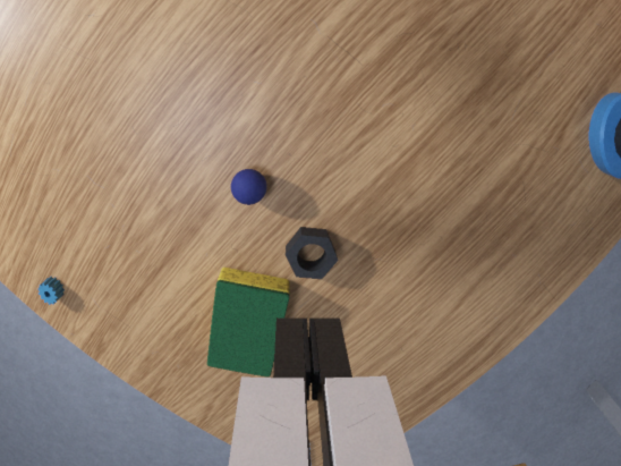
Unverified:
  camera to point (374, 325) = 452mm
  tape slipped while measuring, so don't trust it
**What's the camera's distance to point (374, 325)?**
363mm.

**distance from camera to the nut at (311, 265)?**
I'd say 324mm.

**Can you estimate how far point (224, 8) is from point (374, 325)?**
Looks like 318mm.

